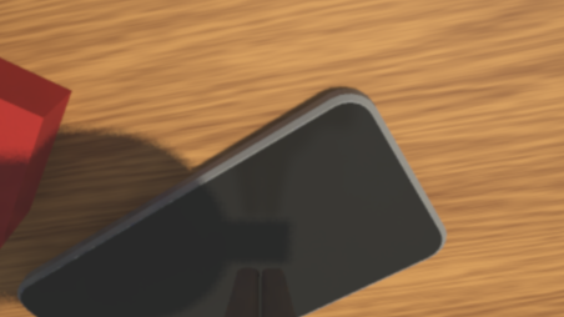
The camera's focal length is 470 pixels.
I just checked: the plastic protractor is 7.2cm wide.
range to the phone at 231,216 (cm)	15.6
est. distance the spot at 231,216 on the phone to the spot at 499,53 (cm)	9.7
